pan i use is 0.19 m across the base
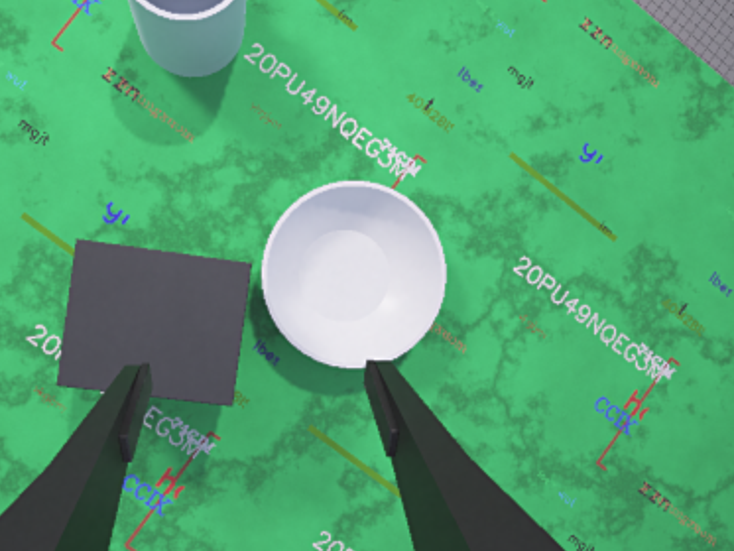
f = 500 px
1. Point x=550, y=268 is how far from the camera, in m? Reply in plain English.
It's roughly 0.424 m from the lens.
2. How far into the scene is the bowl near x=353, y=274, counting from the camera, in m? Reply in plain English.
Its depth is about 0.375 m.
